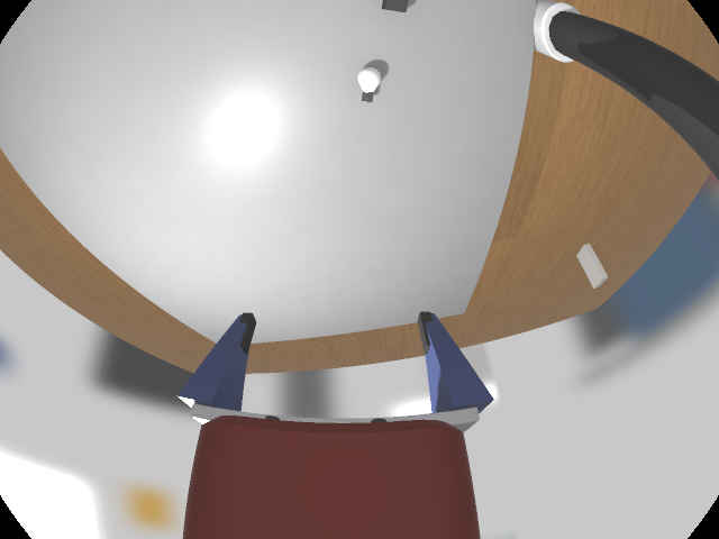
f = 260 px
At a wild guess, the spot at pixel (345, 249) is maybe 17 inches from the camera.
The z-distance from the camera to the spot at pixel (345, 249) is 20.9 inches.
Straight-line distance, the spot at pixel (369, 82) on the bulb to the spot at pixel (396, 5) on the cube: 3.9 inches.
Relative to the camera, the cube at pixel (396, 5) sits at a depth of 6.7 inches.
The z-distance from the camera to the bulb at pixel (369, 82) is 9.6 inches.
